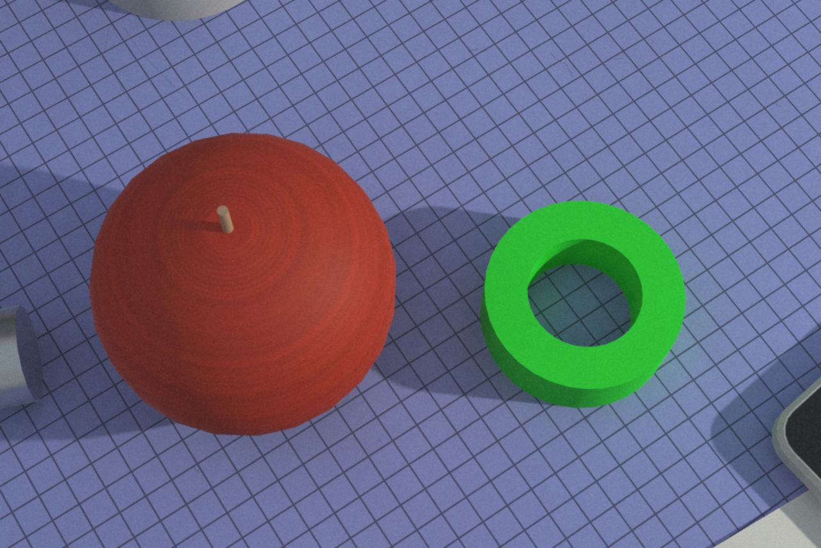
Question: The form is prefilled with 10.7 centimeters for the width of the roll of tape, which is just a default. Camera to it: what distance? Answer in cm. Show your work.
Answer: Actual size ~ 5.5 cm
Endpoints: (490, 258), (670, 348)
Size in pixels = sqrt((670 - 490)**2 + (348 - 258)**2) = 201 px
Focal length ~ 1270 px
Distance = focal length * actual size / size in pixels = 1270 * 5.5 / 201 = 34.8 cm
